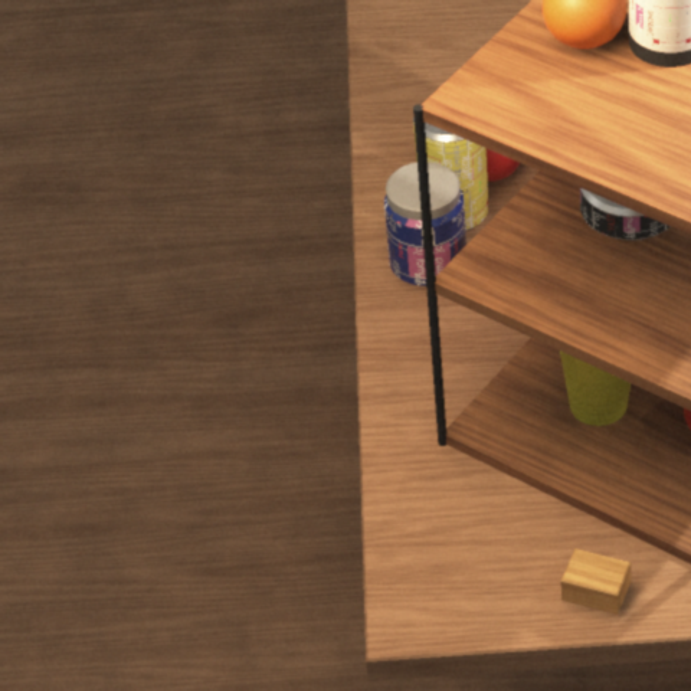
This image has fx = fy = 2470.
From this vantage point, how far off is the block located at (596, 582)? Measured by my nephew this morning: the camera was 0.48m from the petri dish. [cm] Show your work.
Physical span ≈ 5.2 cm
Edge pixels: (565, 573), (626, 589)
Span in the image = √((626 - 565)² + (589 - 573)²) = 63 px
Distance = focal length · physical span / span in the image = 2470 · 5.2 / 63 = 203.9 cm
